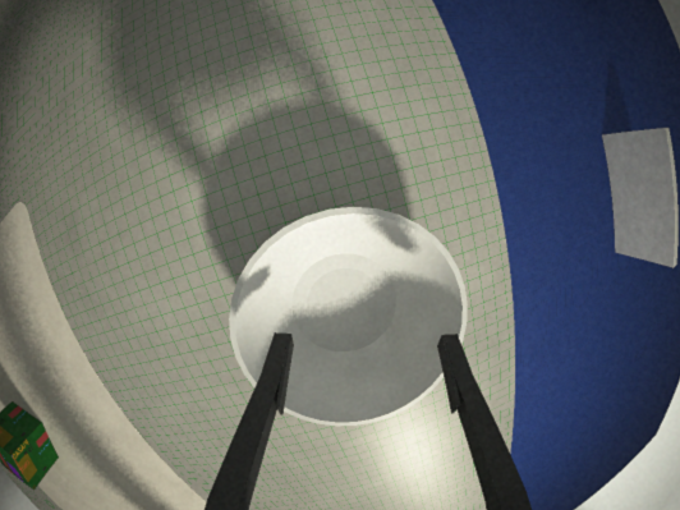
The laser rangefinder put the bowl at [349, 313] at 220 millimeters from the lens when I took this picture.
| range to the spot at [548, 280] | 1396 millimeters |
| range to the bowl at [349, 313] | 220 millimeters |
